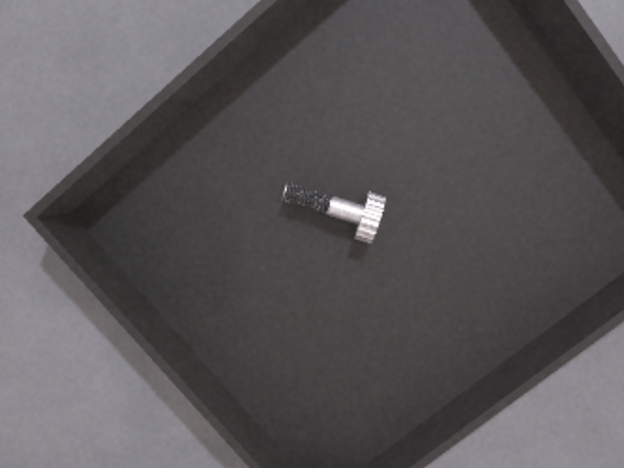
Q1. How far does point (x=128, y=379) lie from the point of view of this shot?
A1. 0.279 m

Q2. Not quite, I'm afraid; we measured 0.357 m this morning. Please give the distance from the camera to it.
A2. 0.357 m

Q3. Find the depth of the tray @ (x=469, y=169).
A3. 0.333 m

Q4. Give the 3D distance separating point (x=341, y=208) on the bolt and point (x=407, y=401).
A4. 0.114 m

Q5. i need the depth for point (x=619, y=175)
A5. 0.33 m

